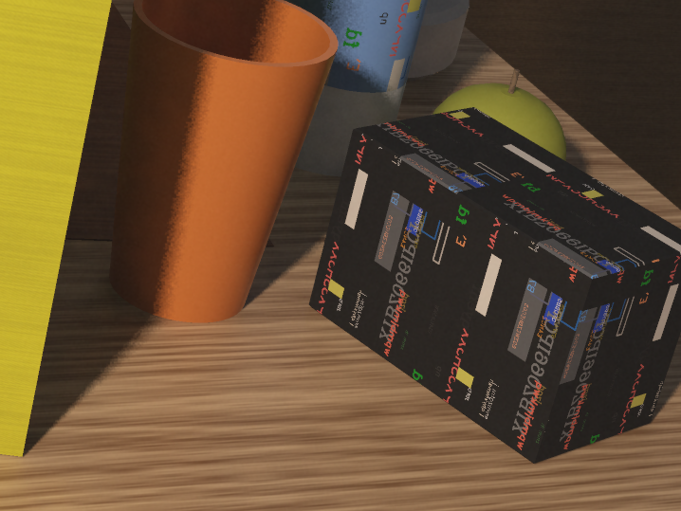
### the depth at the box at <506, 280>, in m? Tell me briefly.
0.796m, roughly.

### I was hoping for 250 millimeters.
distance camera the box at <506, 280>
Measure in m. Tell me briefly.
Somewhere near 0.796m.

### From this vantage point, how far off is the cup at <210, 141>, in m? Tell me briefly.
The cup at <210, 141> sits about 0.795m away.

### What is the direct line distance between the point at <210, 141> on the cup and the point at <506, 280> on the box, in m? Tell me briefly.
0.113m or so.

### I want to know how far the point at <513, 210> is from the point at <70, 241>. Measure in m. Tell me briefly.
Around 0.178m, point to point.

